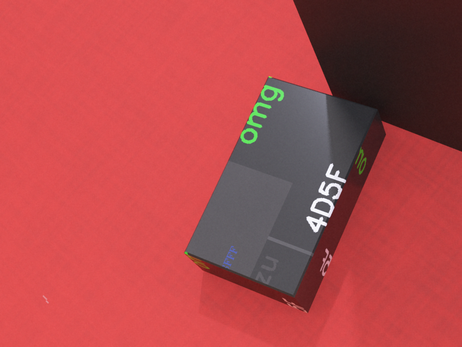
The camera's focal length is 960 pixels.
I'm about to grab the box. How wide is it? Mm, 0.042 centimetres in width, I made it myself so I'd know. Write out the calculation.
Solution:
0.042 centimetres can't be right, so I'll go by the picture.
Distance ≈ 44.9 cm
Edge pixels: (227, 162), (350, 216)
Size in the image = √((350 − 227)² + (216 − 162)²) = 134 px
Actual size = distance × size in the image ÷ focal length = 44.9 × 134 ÷ 960 = 6.3 cm
